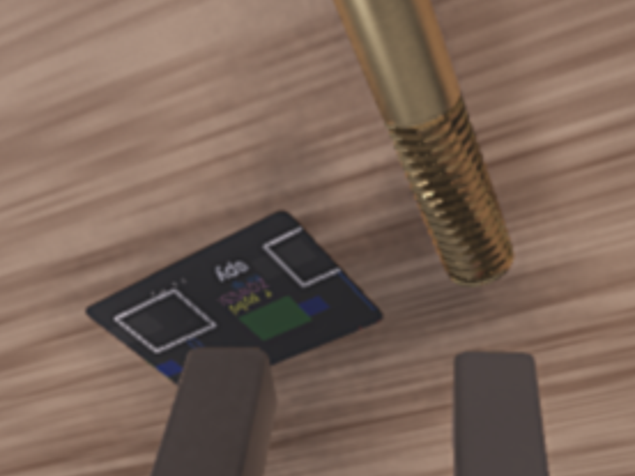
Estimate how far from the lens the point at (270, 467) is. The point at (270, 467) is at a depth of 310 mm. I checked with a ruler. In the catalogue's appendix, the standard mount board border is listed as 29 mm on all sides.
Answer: 310 mm
